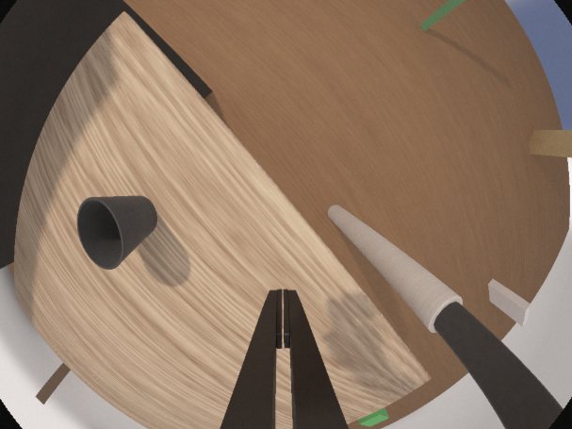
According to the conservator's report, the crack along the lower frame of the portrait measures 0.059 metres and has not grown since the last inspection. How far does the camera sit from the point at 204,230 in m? 0.262
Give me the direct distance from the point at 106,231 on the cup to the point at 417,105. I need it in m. 1.561
